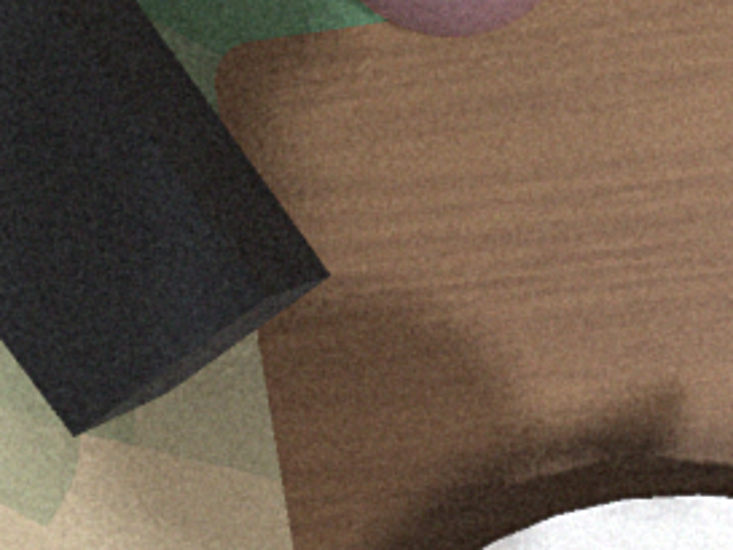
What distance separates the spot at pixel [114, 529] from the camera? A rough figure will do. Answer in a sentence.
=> Relative to the camera, the spot at pixel [114, 529] sits at a depth of 11 inches.
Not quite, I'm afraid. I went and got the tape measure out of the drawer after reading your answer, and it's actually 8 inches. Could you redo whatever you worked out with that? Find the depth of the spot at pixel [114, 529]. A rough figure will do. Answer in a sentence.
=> Seen from the camera, the spot at pixel [114, 529] lies at a depth of 8 inches.
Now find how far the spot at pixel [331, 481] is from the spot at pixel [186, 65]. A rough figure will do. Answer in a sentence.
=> The segment joining the spot at pixel [186, 65] and the spot at pixel [331, 481] has a length of 4 inches.
